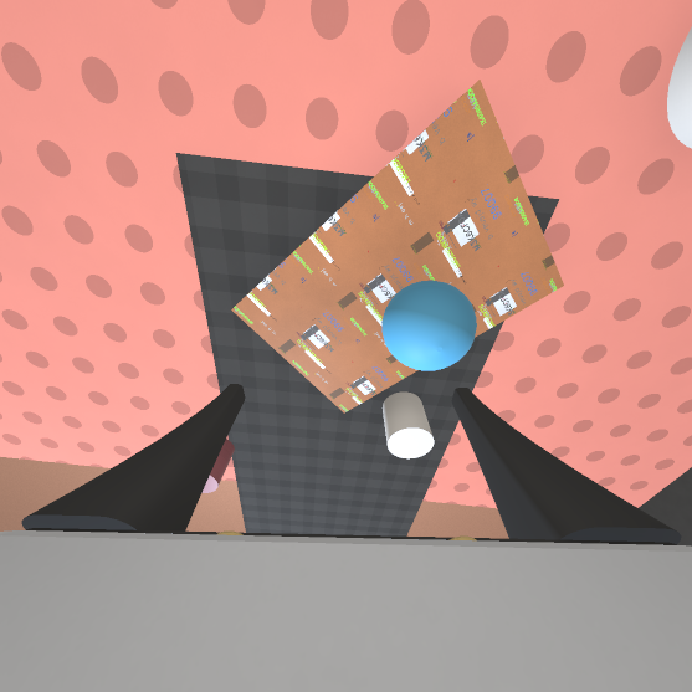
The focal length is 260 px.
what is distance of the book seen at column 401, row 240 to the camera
I'd estimate 17 centimetres.
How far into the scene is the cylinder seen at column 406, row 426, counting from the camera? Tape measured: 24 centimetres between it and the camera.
The depth is 24 centimetres.
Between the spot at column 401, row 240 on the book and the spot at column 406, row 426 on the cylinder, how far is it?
It comes to 16 centimetres.
